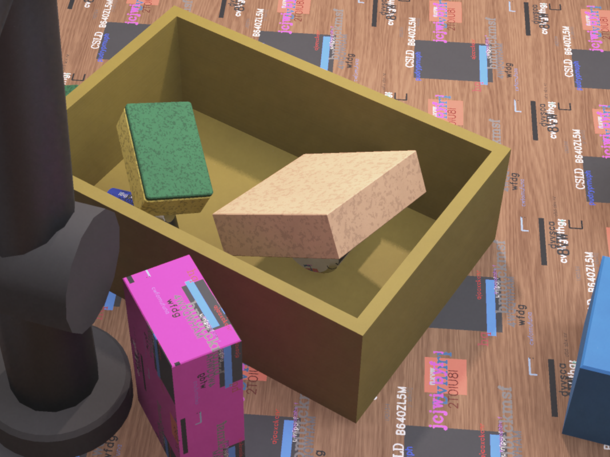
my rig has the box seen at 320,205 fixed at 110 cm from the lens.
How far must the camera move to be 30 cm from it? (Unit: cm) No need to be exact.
80 cm

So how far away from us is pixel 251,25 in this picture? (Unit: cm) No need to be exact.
151 cm

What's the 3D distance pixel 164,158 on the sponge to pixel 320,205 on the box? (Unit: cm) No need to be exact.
18 cm

